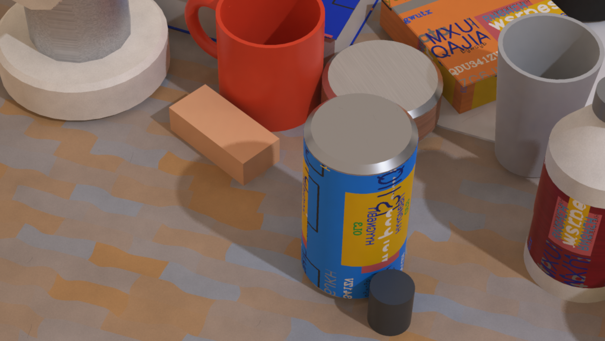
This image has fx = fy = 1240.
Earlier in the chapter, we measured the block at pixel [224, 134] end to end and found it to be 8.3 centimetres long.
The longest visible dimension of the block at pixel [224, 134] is 8.3 centimetres.
